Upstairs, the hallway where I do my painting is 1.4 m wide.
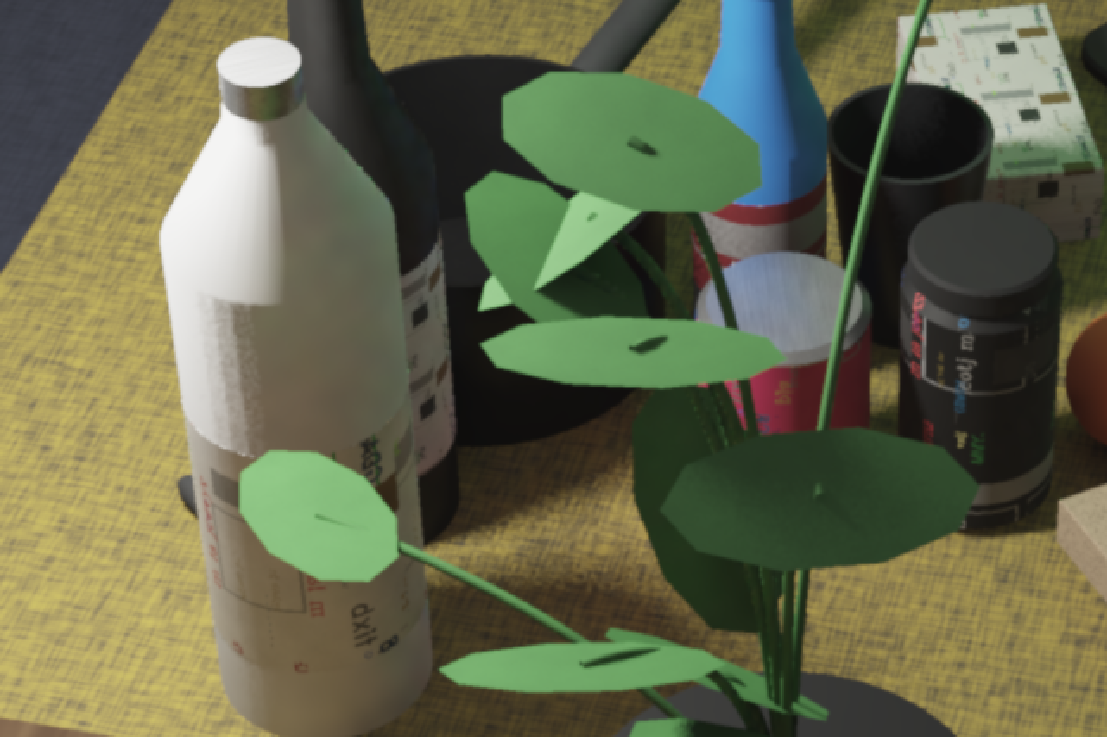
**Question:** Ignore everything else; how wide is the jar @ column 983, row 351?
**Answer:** Probably around 0.07 m.

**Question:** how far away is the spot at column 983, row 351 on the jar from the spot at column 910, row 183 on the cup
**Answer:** About 0.12 m apart.

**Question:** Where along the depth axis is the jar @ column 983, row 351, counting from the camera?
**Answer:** 1.57 m or so.

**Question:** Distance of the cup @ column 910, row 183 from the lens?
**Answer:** Its depth is about 1.66 m.

